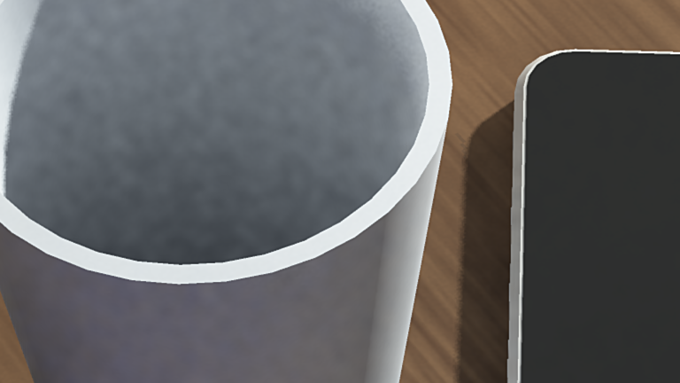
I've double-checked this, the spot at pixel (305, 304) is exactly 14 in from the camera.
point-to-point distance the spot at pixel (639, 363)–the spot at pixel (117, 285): 5 in.
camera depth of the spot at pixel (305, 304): 14 in.
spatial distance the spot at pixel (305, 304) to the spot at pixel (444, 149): 5 in.
